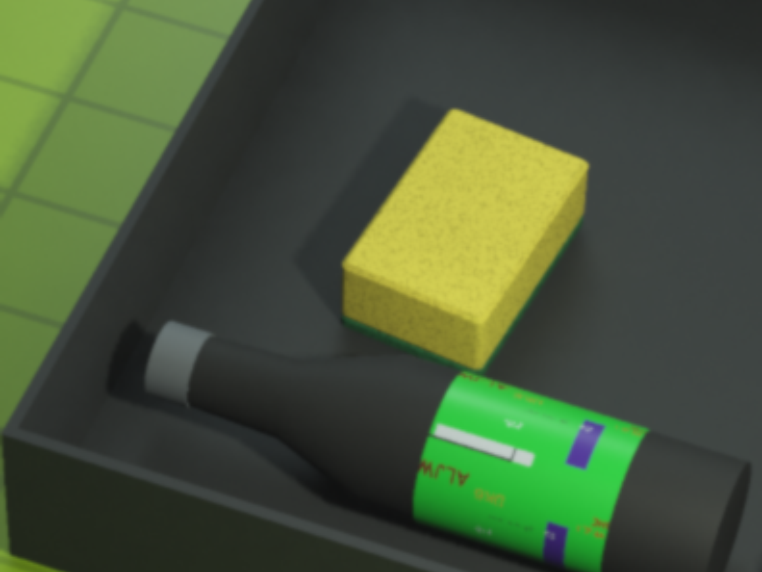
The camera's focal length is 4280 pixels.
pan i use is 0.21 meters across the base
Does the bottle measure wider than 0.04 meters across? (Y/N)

Y

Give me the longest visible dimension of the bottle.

Looks like 0.23 meters.

